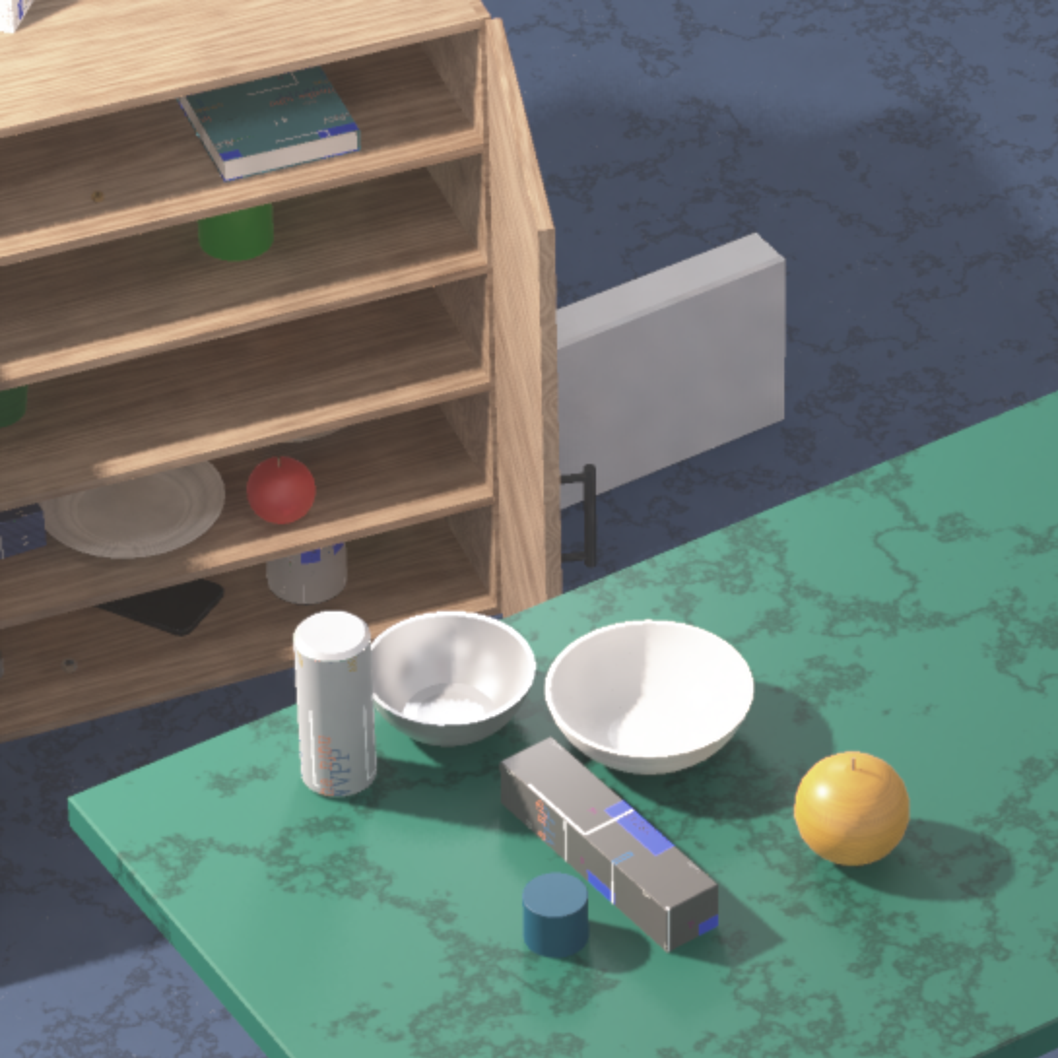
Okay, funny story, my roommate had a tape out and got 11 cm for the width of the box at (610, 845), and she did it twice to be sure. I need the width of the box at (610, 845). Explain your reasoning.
Physical size ≈ 11.0 cm (given)
There's nothing to calculate: the width is 11.0 cm.
